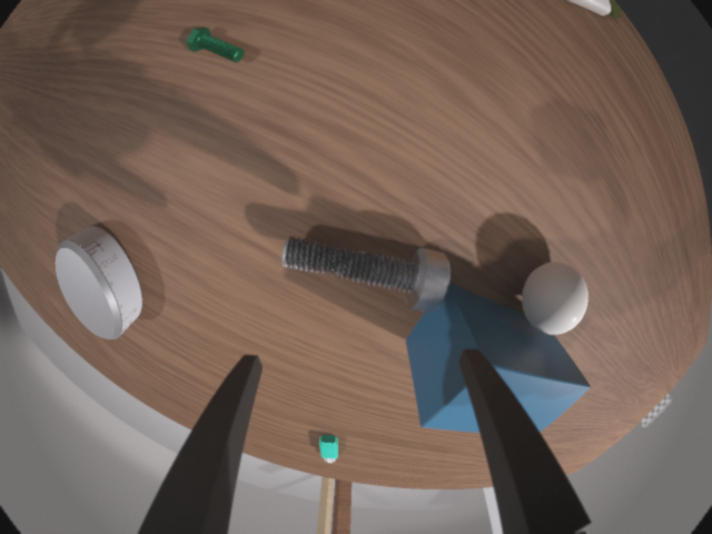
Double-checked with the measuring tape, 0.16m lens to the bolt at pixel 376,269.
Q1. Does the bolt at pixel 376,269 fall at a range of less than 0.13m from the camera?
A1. no

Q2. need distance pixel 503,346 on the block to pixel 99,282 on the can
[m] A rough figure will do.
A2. approximately 0.31m

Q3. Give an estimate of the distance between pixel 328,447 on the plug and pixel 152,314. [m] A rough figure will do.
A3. approximately 0.27m

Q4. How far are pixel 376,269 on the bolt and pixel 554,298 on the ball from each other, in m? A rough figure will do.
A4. approximately 0.13m

